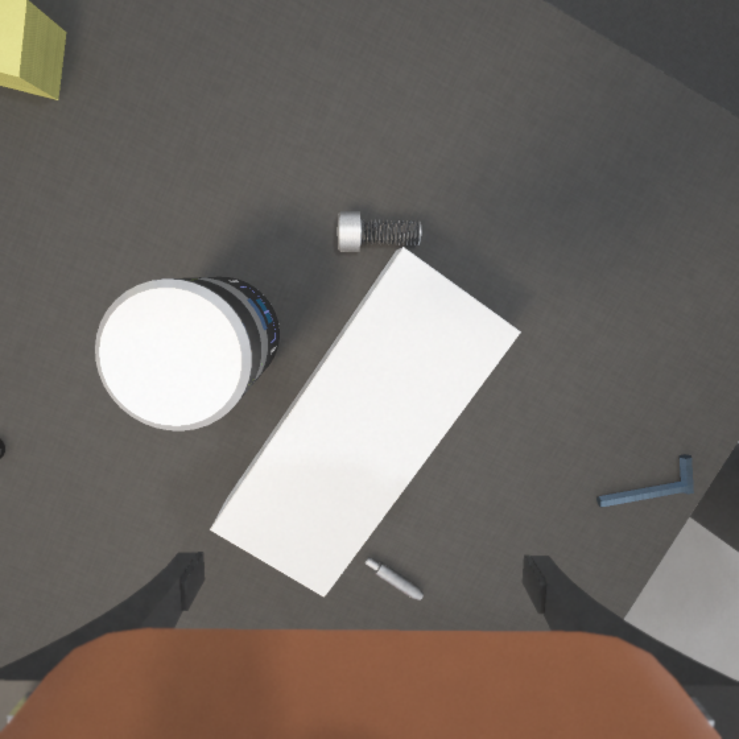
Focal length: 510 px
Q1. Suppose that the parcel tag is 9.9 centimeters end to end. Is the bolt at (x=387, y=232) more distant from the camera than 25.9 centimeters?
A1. Yes

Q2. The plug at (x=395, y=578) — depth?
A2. ~37.9 centimeters

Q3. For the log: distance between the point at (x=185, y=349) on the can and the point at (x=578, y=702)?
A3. ~21.5 centimeters

